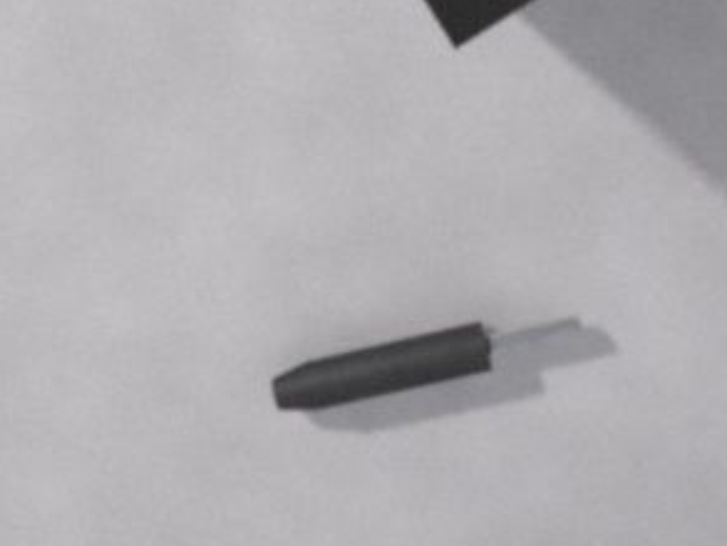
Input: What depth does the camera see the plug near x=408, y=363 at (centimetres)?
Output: 23.6 centimeters
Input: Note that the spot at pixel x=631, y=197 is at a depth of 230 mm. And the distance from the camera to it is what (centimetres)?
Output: 23 centimeters
